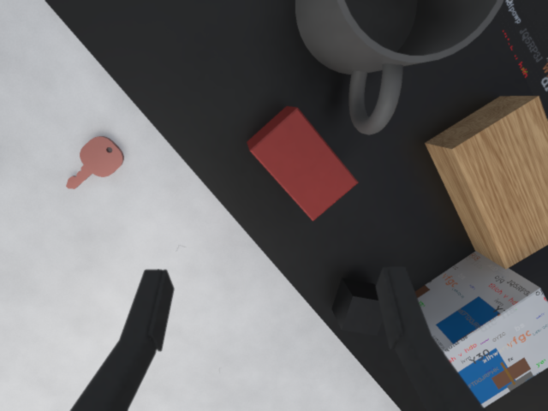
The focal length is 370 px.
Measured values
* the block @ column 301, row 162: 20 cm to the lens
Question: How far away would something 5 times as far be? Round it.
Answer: 100 cm

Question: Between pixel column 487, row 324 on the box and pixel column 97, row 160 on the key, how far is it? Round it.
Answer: 26 cm

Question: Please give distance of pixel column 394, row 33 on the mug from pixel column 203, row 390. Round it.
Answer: 29 cm

